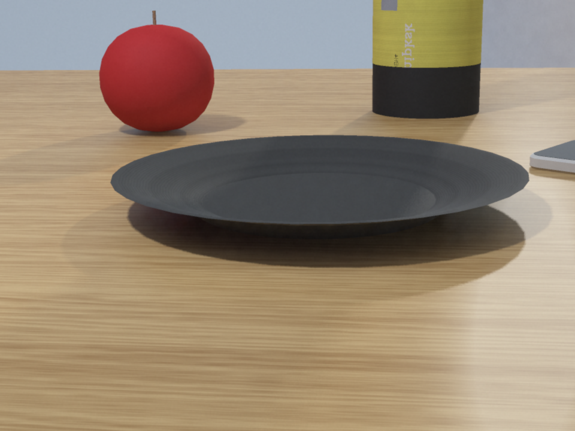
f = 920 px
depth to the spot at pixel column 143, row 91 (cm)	64.1
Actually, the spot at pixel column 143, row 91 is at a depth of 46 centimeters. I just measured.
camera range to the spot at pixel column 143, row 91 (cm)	46
